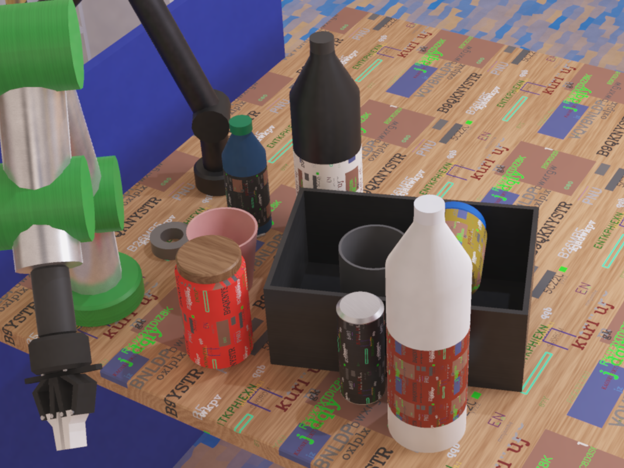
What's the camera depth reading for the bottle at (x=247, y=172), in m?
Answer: 1.62m
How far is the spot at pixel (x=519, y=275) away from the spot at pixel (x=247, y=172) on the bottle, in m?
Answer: 0.38m
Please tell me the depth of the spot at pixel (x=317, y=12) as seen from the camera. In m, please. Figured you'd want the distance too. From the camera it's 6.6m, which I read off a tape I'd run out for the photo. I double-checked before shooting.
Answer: 6.6m
